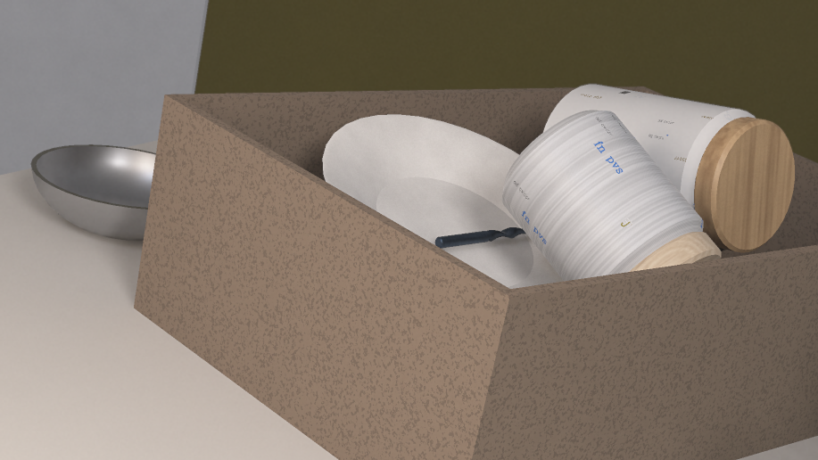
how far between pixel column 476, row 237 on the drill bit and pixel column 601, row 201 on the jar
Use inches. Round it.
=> 4
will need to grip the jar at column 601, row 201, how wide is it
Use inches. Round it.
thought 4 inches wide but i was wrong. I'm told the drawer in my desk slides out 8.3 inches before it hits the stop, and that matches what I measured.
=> 3
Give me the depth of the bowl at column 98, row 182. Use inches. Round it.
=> 39
